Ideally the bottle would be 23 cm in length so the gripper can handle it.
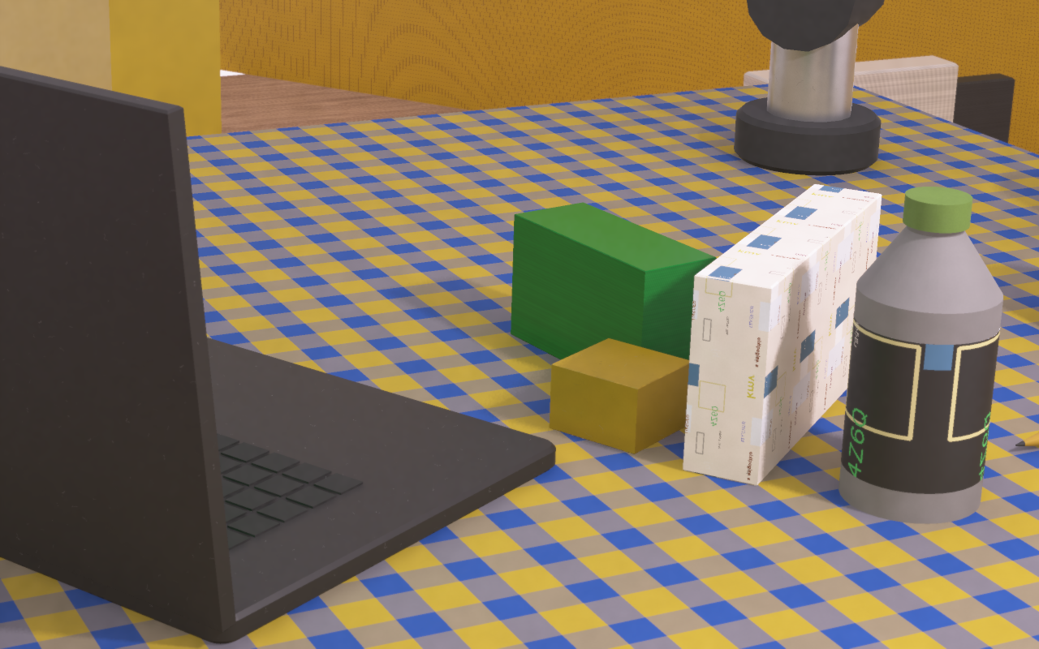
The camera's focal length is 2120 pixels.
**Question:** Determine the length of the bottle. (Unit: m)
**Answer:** 0.154 m

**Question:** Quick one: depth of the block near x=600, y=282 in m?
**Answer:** 1.117 m

